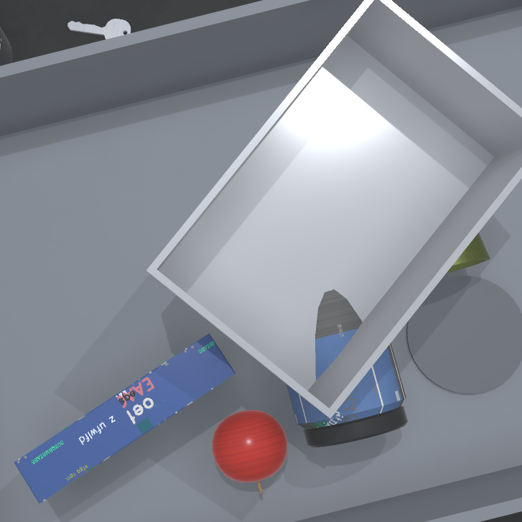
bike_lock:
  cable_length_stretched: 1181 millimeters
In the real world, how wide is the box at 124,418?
Just about 35 millimeters.
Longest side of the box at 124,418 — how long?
Somewhere around 169 millimeters.
